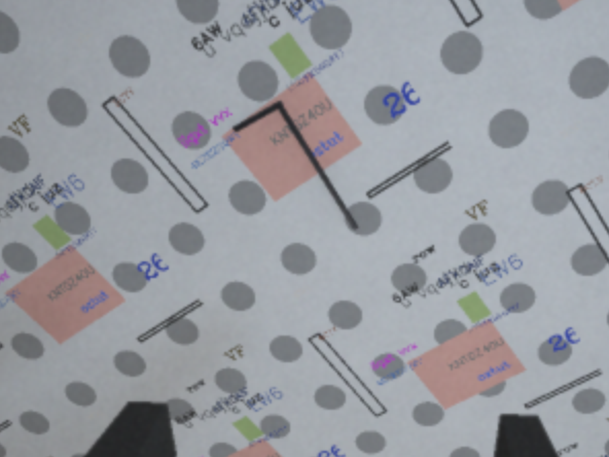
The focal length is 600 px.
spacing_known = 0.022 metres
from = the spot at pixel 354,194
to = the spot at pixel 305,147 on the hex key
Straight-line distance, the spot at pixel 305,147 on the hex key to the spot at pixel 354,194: 0.022 metres.
